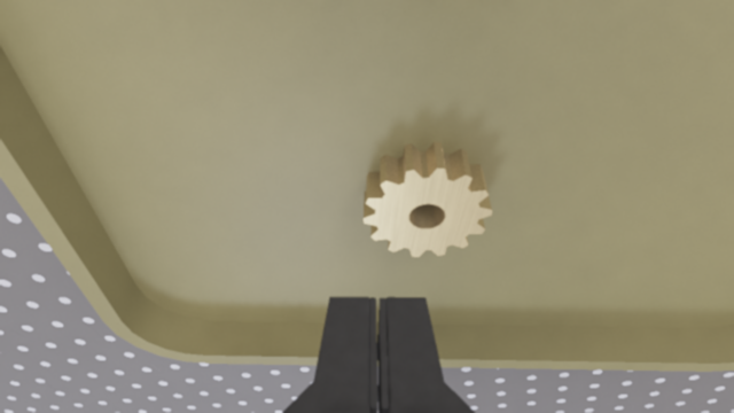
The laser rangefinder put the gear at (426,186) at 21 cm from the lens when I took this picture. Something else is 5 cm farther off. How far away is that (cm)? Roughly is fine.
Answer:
It works out to 26 cm.
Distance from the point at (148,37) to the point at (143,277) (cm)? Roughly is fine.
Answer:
I get 16 cm.
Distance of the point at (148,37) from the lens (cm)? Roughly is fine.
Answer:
Depth: 18 cm.
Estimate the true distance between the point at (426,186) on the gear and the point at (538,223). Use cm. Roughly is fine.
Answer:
It comes to 8 cm.
